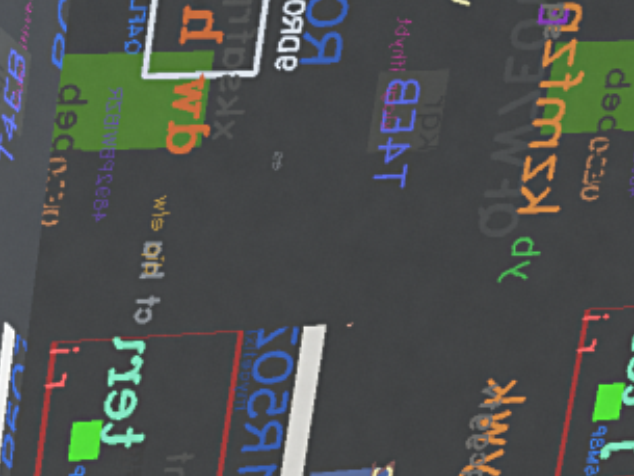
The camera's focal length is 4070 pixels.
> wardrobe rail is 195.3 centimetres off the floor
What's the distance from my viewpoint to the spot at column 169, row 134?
The camera depth at the spot at column 169, row 134 is 51.3 centimetres.
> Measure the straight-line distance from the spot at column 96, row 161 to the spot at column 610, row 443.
Between the spot at column 96, row 161 and the spot at column 610, row 443, the distance is 9.6 centimetres.
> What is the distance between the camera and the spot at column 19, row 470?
The z-distance from the camera to the spot at column 19, row 470 is 52.3 centimetres.
